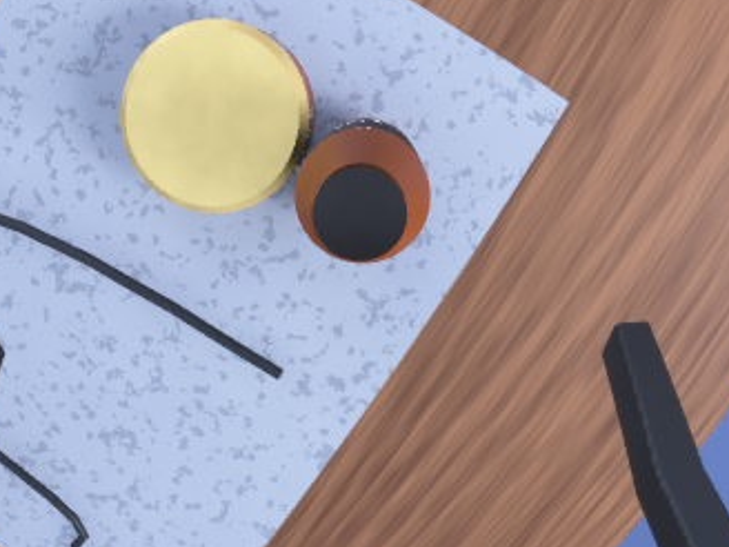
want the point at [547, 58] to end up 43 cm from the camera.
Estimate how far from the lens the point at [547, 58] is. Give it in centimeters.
30.8
